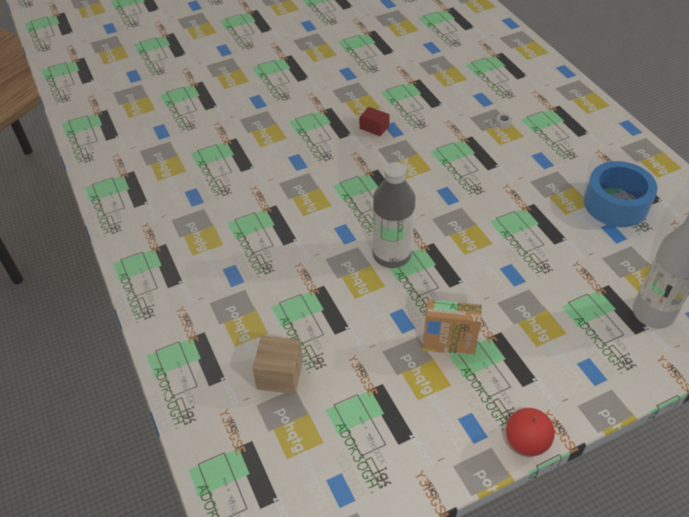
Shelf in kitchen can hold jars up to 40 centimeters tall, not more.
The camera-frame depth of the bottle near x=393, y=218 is 106 centimeters.
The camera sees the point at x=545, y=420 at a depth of 92 centimeters.
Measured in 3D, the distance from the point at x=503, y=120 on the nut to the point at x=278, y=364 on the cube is 67 centimeters.
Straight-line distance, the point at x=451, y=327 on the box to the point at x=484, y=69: 68 centimeters.
